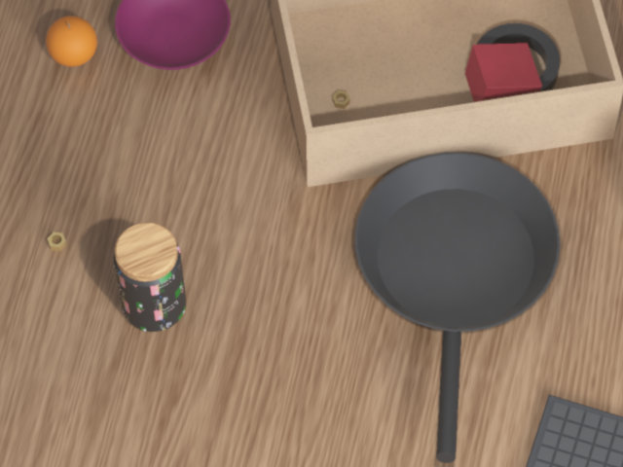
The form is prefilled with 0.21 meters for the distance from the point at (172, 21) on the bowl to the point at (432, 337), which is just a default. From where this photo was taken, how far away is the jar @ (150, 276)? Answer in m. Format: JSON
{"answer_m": 2.47}
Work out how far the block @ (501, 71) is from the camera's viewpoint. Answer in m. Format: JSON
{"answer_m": 2.66}
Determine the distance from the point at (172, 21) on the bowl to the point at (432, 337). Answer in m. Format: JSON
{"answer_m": 0.54}
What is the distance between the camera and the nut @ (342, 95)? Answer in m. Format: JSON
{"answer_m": 2.74}
